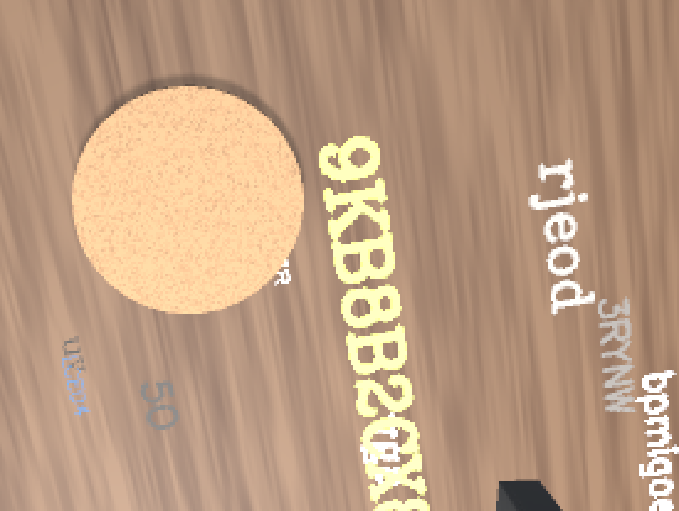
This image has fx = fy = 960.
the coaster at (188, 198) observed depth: 15 inches.
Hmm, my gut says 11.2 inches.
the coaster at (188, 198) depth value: 15 inches.
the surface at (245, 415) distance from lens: 16.3 inches.
